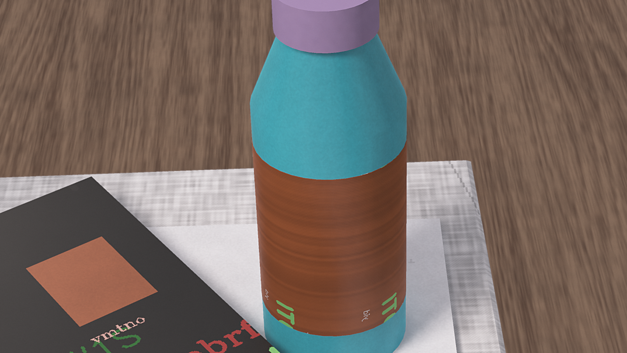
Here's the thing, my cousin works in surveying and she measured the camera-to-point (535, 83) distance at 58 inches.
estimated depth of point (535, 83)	58 inches
